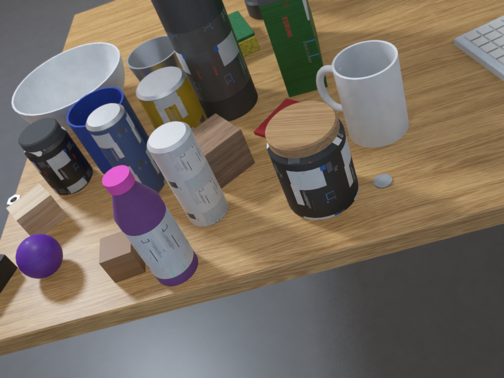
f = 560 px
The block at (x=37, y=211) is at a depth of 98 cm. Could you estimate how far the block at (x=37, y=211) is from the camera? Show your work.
Depth = 98.0 cm (from the question)
There's nothing to calculate: the depth is 98.0 cm.
